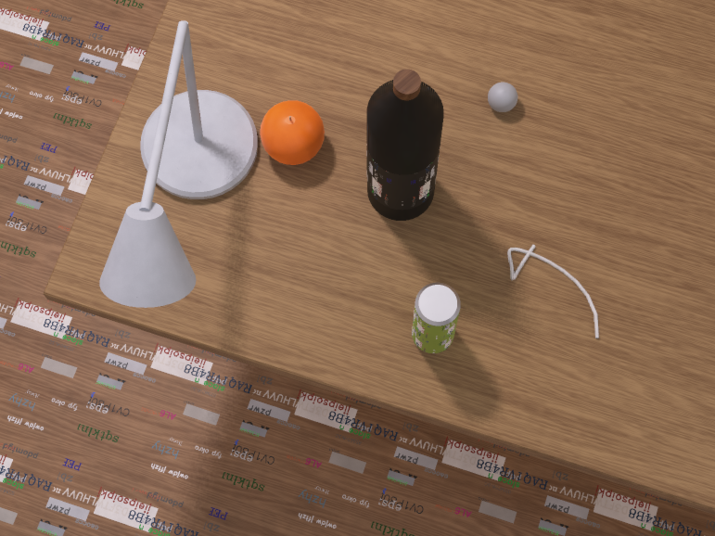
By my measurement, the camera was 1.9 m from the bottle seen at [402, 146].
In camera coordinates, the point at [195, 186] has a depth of 2.19 m.
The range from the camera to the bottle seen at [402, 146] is 1.9 m.
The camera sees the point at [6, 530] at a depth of 2.88 m.
